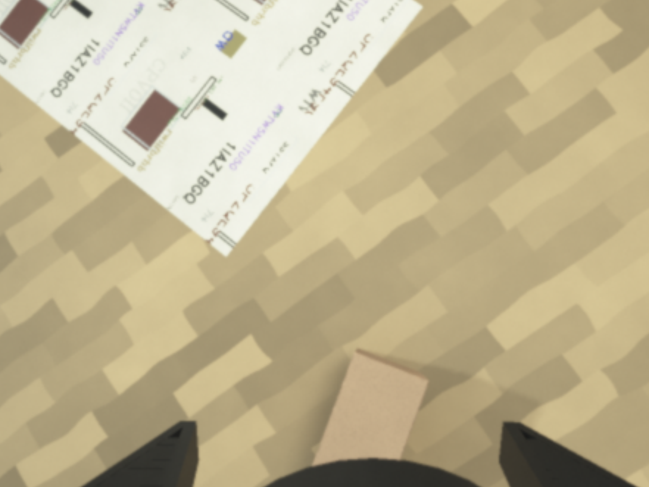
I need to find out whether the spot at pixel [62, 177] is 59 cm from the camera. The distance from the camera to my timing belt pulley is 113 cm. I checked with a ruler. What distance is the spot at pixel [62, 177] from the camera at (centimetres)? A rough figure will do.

44 cm

